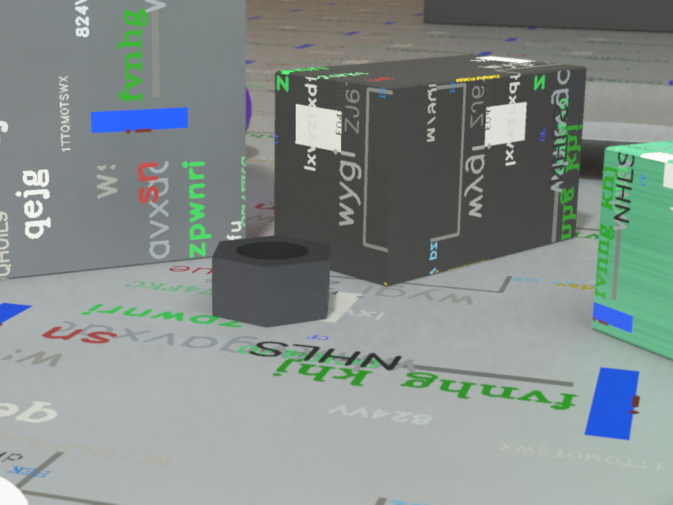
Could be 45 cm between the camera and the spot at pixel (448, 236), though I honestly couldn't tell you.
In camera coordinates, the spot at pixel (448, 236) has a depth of 48 cm.
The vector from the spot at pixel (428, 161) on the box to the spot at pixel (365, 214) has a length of 3 cm.
